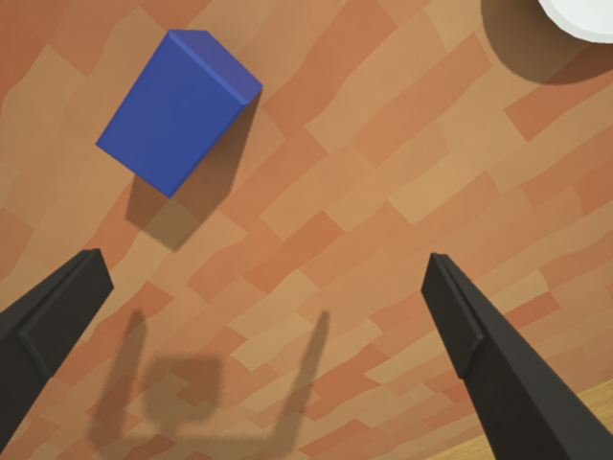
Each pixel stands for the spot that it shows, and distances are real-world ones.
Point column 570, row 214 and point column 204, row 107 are 19.8 cm apart.
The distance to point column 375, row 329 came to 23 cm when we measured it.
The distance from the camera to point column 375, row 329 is 23 cm.
